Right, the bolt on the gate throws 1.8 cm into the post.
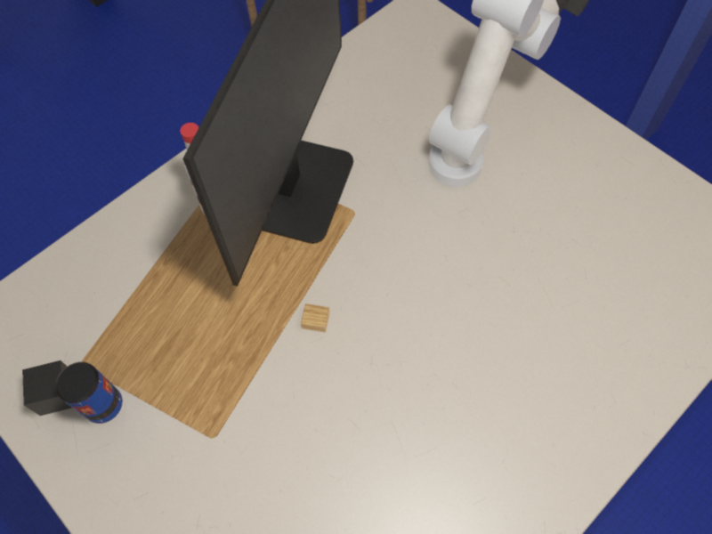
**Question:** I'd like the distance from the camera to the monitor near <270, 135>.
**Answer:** 110.1 cm

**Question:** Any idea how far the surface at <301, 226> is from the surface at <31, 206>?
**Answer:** 146.2 cm

